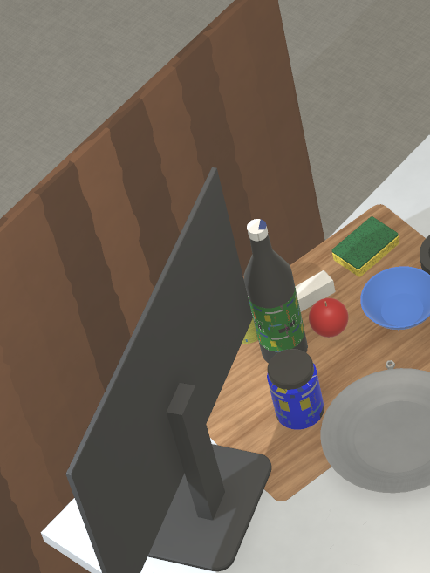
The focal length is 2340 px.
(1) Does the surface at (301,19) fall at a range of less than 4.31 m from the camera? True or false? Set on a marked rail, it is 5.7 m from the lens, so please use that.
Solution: false
